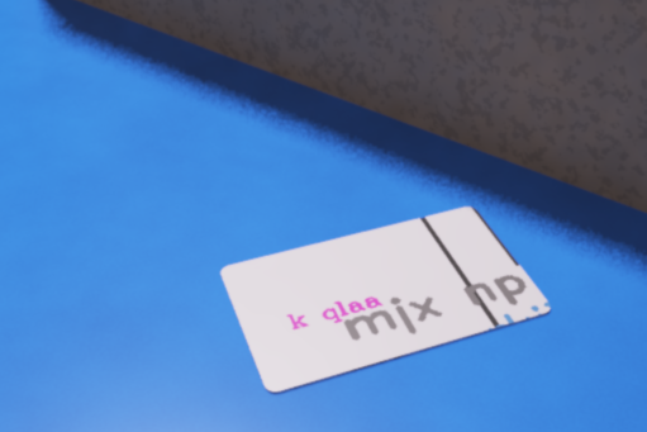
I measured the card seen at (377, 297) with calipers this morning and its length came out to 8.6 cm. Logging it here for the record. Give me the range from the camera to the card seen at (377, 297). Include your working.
Physical size = 8.6 cm (from the question)
Edge pixels: (243, 332), (510, 253)
Size in pixels = √((510 - 243)² + (332 - 253)²) = 278 px
Focal length ≈ 930 px
Depth = focal length × physical size / size in pixels = 930 × 8.6 / 278 = 28.8 cm
